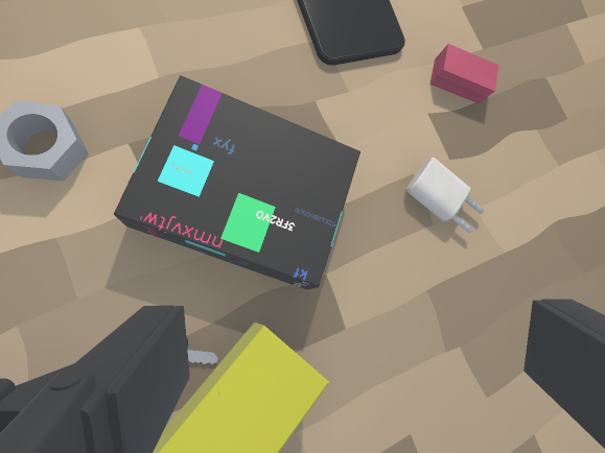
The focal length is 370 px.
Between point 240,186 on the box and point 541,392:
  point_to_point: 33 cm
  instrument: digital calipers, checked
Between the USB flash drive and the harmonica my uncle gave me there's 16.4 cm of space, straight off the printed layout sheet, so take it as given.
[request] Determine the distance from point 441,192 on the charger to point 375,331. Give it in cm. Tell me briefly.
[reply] Straight line: 13.7 centimetres.
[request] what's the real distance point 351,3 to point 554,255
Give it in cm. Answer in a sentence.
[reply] I get 32.4 centimetres.
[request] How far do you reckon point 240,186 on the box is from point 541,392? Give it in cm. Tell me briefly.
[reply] Straight line: 33 centimetres.
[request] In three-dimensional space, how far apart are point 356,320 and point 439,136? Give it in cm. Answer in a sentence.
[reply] I get 20.3 centimetres.
